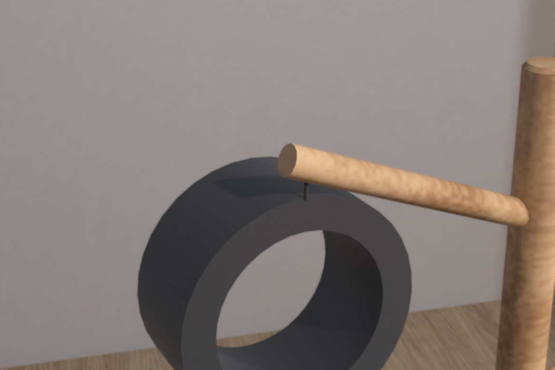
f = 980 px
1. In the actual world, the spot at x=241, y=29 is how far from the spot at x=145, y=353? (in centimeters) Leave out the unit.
95.5
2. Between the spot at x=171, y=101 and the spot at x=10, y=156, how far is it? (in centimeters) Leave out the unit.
43.4
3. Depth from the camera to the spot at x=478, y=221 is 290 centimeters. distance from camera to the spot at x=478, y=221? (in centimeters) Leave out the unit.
290
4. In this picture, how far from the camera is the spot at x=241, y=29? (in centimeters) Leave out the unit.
250.9
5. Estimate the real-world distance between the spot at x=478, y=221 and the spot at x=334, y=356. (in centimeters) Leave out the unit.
254.4
